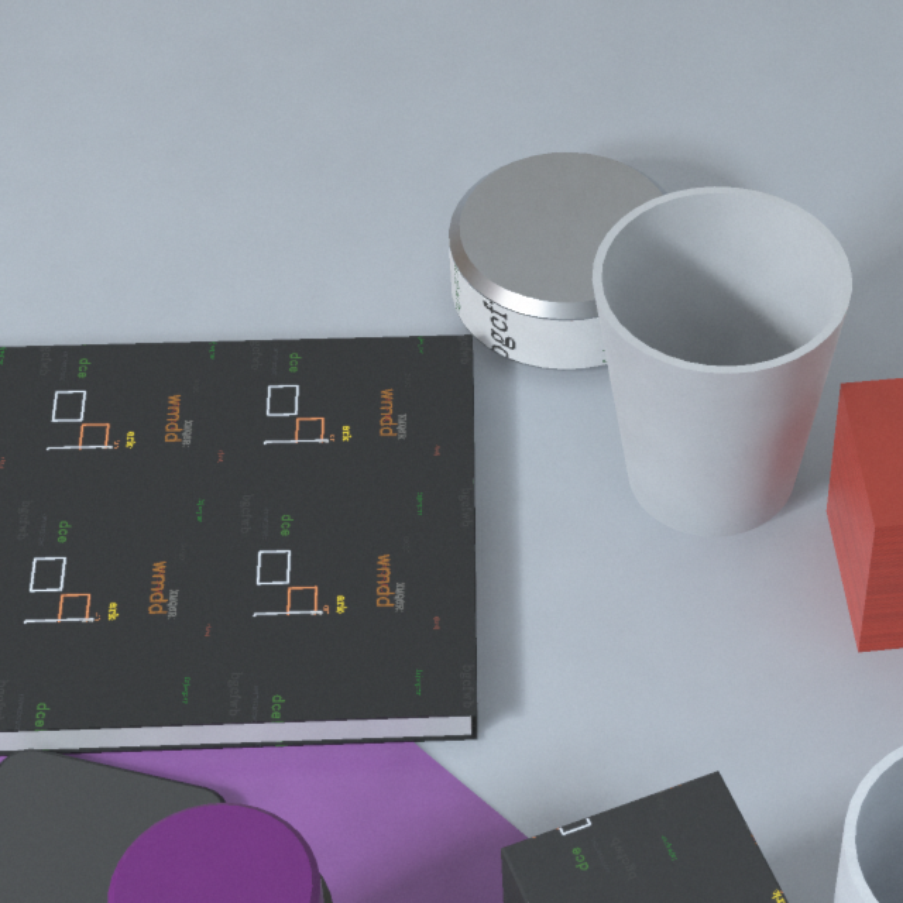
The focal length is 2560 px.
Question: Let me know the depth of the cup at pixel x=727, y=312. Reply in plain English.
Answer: The camera is 34.6 inches from the cup at pixel x=727, y=312.

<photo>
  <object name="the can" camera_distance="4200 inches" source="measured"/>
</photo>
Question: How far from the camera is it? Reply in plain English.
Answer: It looks closer to 35.9 inches, so I'd double-check that 4200 inches.

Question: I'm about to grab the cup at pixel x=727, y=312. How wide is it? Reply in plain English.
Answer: Somewhere near 3 inches.

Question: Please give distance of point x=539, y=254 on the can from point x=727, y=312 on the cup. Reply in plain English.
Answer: About 3 inches apart.

